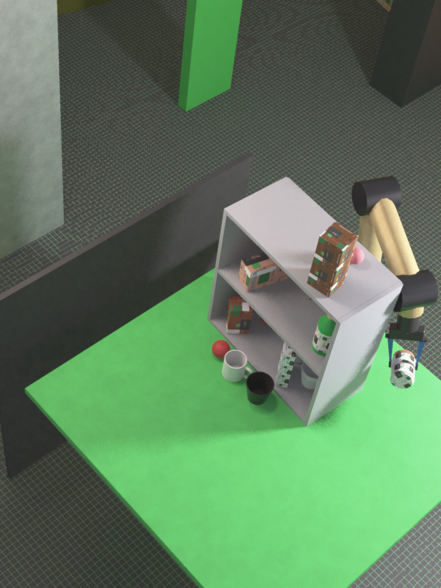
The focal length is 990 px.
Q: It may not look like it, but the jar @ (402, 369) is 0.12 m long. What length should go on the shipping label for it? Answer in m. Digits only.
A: 0.12
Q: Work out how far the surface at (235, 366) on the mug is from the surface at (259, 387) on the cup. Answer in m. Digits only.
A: 0.11
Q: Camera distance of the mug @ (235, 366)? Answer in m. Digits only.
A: 3.12
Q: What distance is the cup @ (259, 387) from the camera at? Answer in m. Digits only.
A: 3.07
